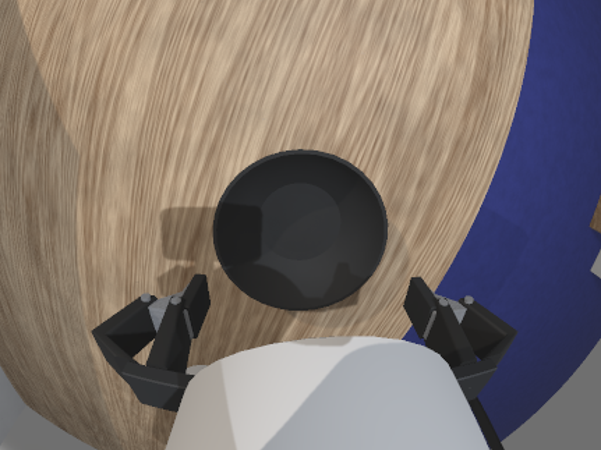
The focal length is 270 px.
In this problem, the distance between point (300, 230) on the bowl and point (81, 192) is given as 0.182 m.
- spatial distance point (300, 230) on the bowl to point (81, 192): 0.182 m
